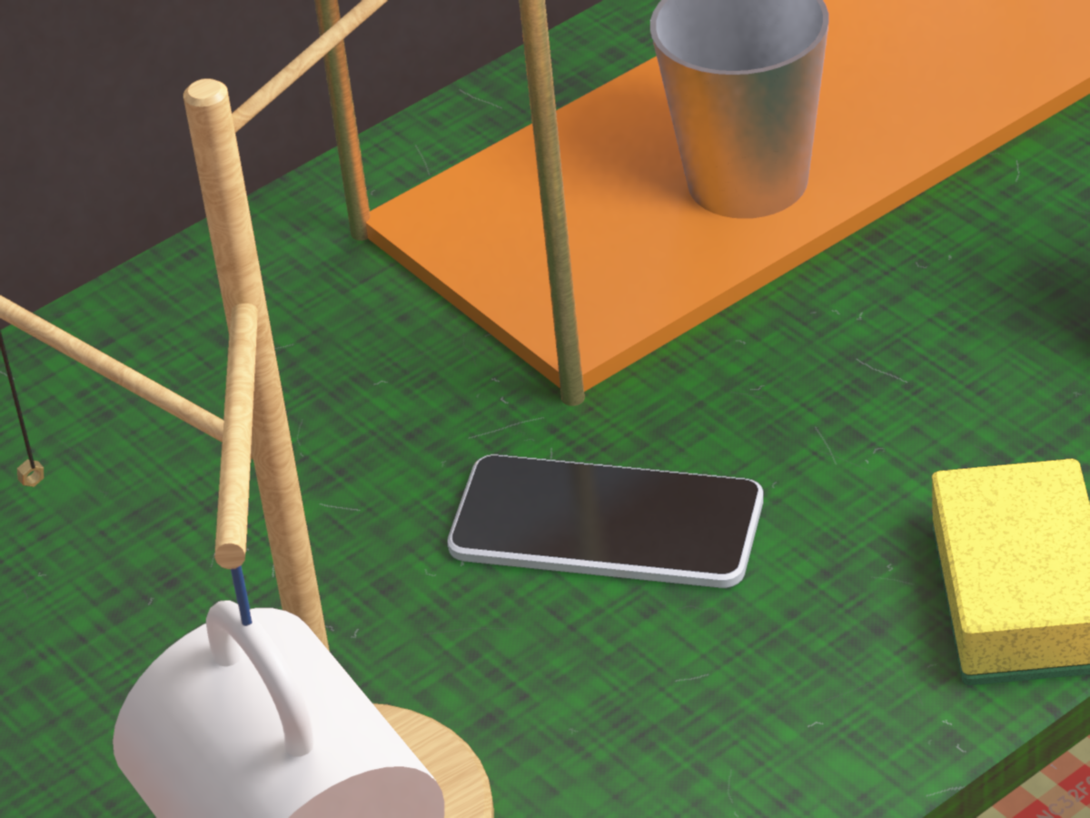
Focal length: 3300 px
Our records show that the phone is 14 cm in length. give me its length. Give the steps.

True size = 14.0 cm (as stated)
Answer: 14.0 cm
